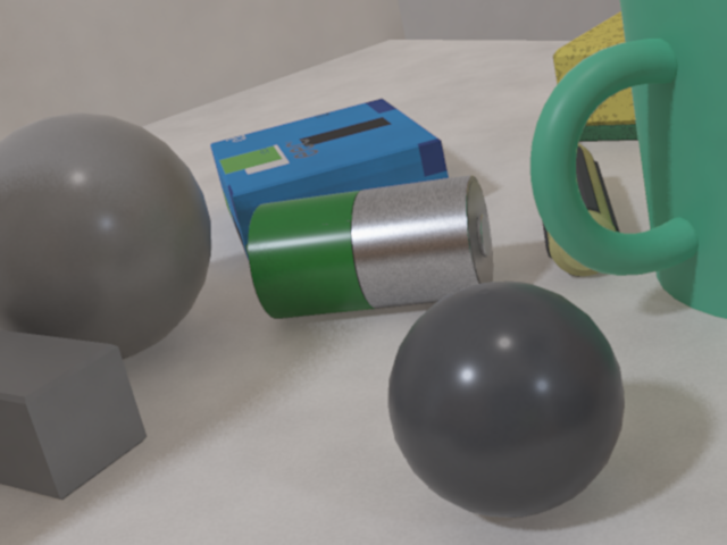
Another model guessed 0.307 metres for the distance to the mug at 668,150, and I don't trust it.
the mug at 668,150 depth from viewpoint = 0.26 metres.
